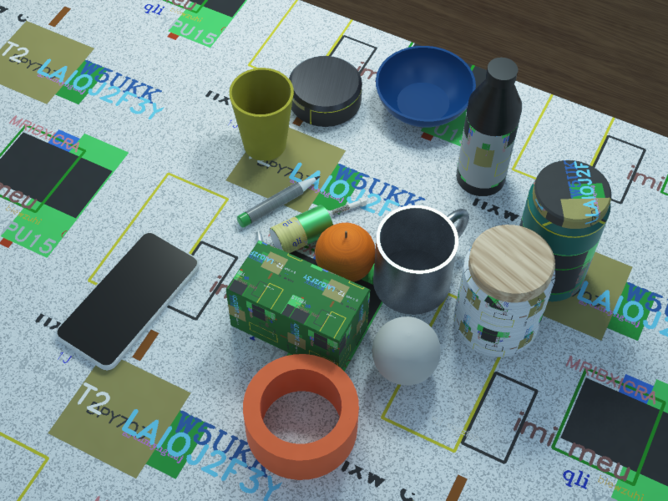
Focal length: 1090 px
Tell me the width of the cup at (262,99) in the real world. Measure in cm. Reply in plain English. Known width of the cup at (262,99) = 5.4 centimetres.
5.4 cm
